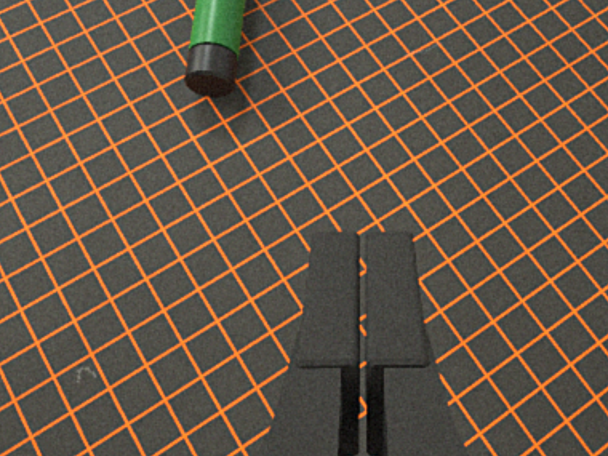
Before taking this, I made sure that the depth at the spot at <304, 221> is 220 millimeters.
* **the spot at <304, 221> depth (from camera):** 220 millimeters
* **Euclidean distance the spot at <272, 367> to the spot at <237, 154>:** 69 millimeters
